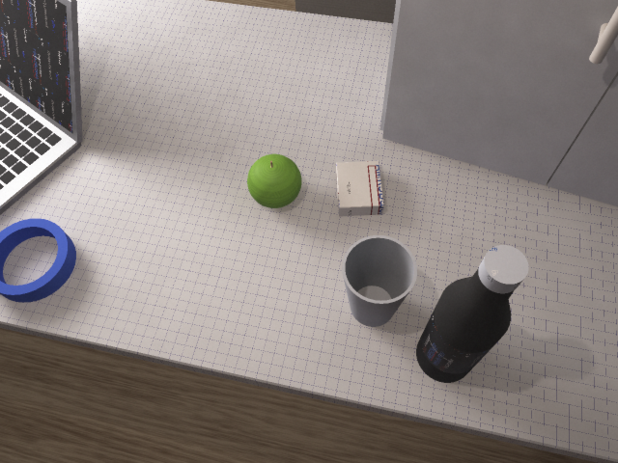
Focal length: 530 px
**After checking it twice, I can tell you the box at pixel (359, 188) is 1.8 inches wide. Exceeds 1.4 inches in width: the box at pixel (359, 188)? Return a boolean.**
true

